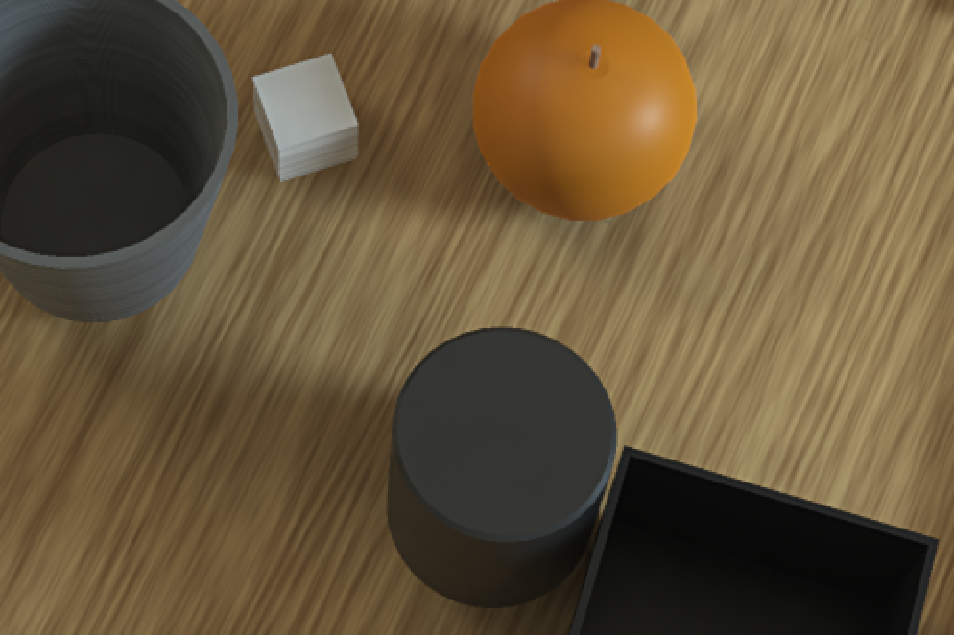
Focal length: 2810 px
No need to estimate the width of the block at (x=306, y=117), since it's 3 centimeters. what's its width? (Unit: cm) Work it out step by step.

Actual span: about 3.0 cm (from the question)
There's nothing to calculate: the width is 3.0 cm.
